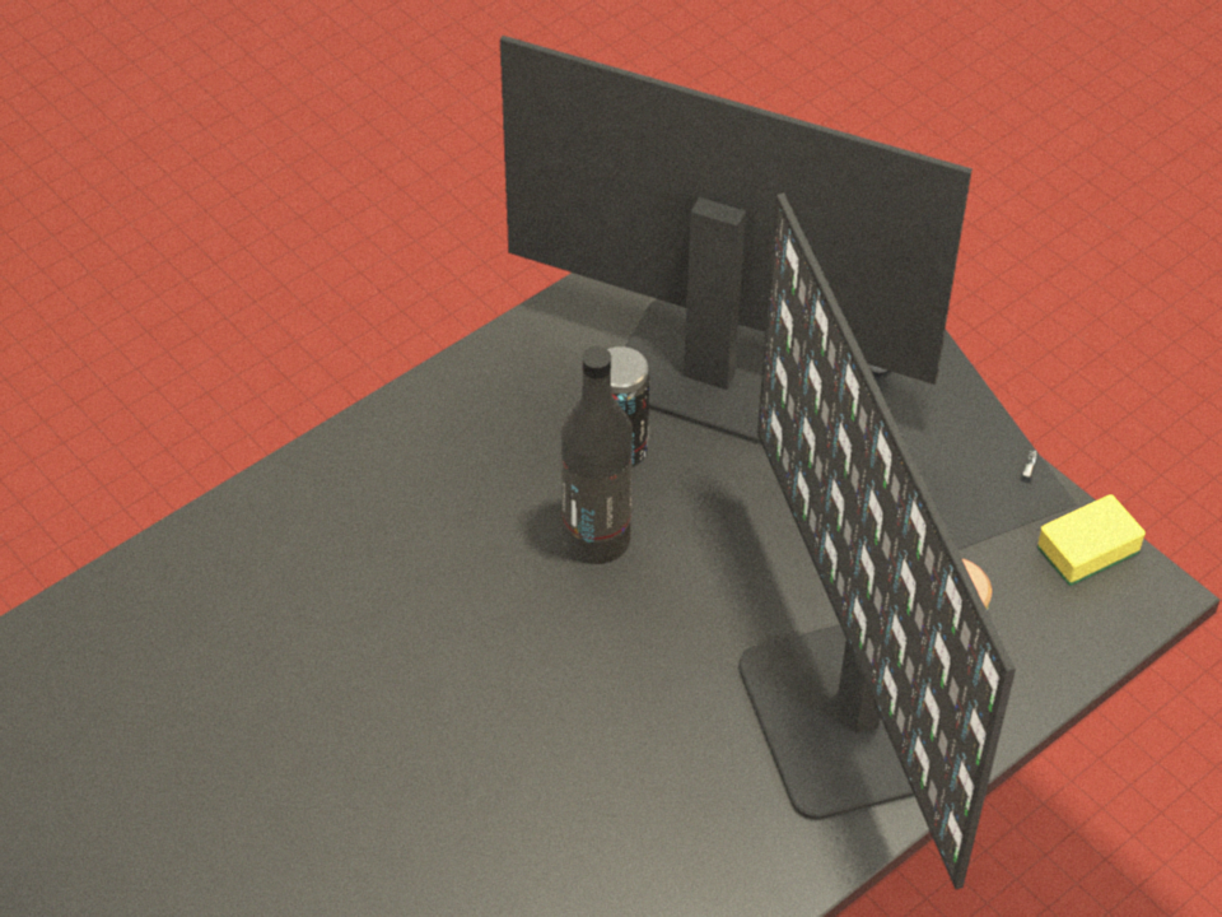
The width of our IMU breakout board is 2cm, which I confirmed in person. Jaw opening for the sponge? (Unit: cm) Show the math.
Distance from the camera ≈ 260.3 cm
Edges: (1077, 511), (1104, 568)
Apparent span = √((1104 − 1077)² + (568 − 511)²) = 63 px
Focal length ≈ 2350 px
Real span = distance from the camera × apparent span / focal length = 260.3 × 63 / 2350 = 7.0 cm
